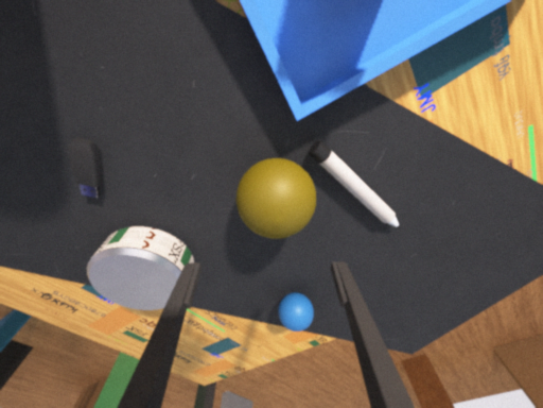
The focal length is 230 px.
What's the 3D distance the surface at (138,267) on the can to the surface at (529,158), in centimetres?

33.3 cm

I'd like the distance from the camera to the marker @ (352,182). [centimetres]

17.7 cm

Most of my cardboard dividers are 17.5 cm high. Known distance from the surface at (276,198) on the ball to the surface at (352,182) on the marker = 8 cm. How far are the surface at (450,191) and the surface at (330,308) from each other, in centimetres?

20.7 cm

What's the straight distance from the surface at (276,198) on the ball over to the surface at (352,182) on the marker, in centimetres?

8 cm

